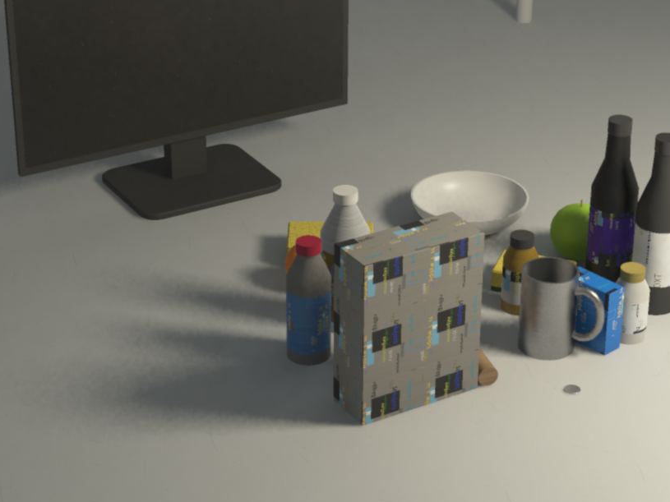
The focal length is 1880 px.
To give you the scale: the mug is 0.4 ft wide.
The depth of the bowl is 10.6 ft.
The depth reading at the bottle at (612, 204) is 9.5 ft.
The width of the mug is 0.4 ft.
